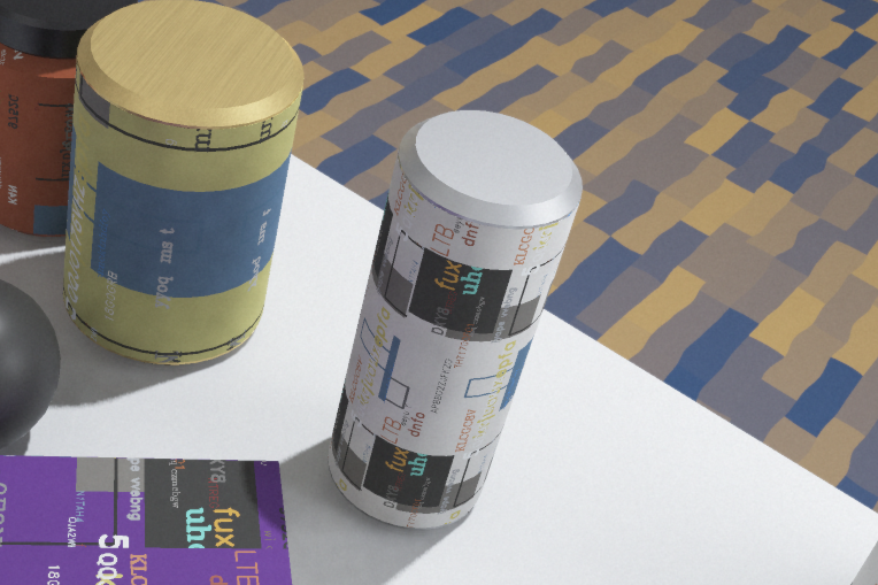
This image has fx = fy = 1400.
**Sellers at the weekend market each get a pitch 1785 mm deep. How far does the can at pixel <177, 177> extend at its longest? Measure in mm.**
126 mm

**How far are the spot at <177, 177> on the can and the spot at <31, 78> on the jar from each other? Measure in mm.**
83 mm

